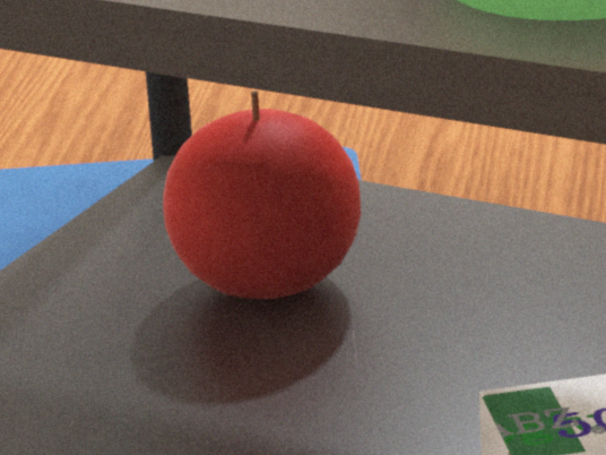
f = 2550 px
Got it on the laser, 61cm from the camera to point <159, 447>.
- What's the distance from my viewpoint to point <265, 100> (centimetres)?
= 85
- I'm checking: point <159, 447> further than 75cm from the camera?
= nope
